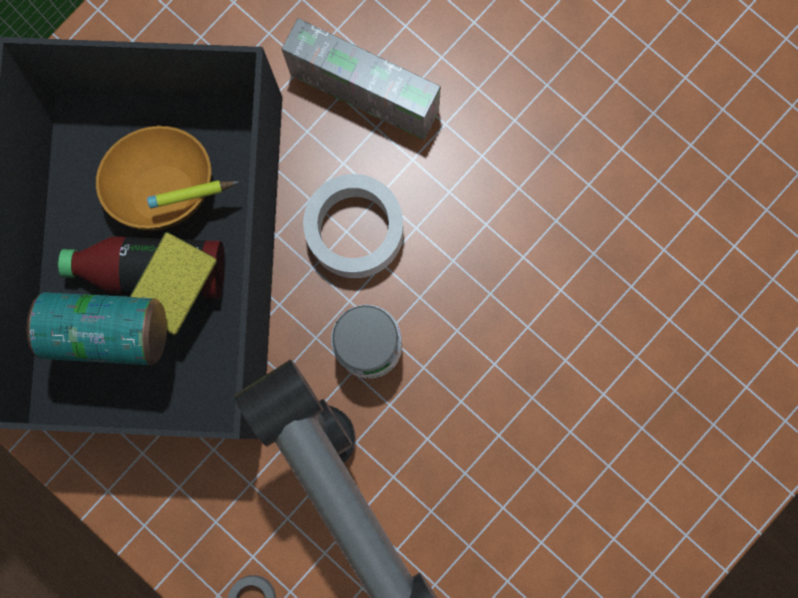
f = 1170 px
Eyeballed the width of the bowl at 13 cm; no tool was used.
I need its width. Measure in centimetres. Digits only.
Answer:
12
